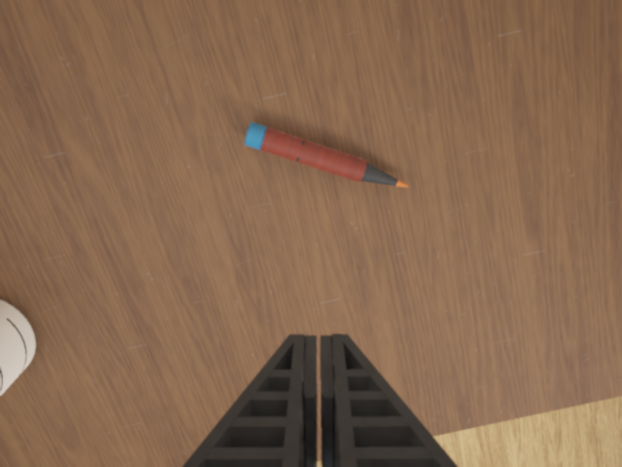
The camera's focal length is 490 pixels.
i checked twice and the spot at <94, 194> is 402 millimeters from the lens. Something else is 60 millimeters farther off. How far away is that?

462 millimeters.

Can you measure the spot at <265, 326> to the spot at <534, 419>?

1726 millimeters.

